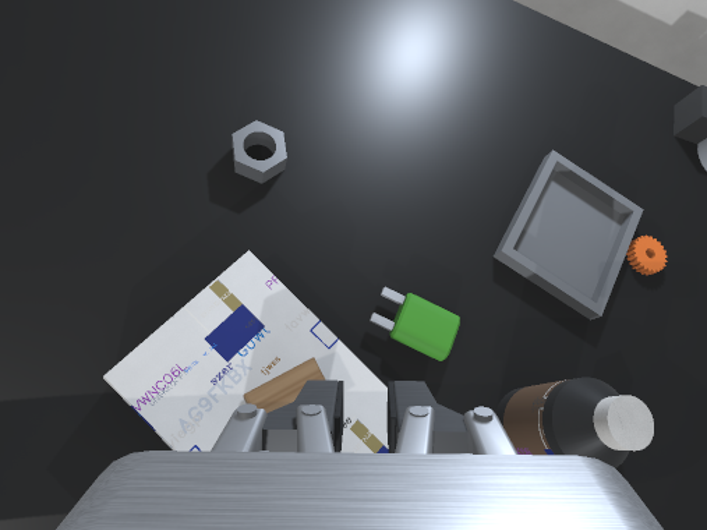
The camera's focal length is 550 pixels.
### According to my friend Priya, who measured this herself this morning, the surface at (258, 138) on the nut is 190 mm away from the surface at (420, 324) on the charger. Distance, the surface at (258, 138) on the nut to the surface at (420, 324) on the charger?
190 mm

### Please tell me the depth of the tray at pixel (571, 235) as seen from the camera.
469 mm

